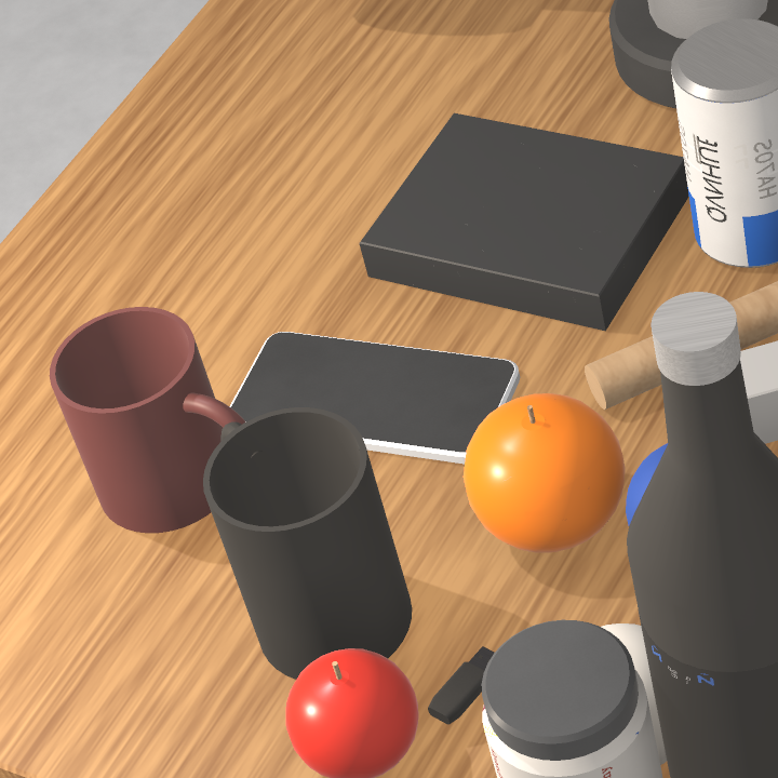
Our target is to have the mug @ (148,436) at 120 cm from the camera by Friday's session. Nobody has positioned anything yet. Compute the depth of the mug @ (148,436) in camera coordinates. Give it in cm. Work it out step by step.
Real span ≈ 11.5 cm
Opposite edges: (110, 311), (197, 521)
Span in the image = √((197 - 110)² + (521 - 311)²) = 227 px
Focal length ≈ 2450 px
Depth = focal length · real span / span in the image = 2450 · 11.5 / 227 = 124.1 cm
